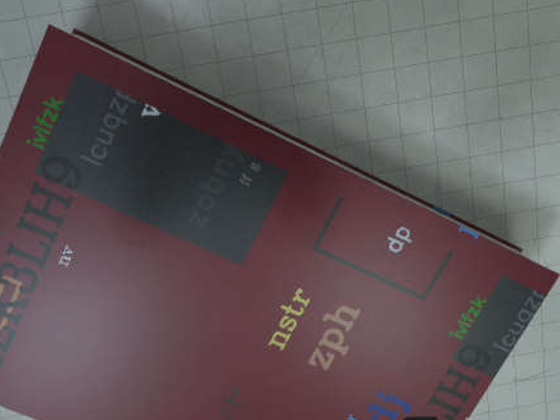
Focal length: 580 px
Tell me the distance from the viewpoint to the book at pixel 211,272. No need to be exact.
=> That's 20 centimetres.
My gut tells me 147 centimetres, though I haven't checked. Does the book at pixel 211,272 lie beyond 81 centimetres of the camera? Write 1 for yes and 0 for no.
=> 0
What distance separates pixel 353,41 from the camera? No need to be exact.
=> Roughly 21 centimetres.
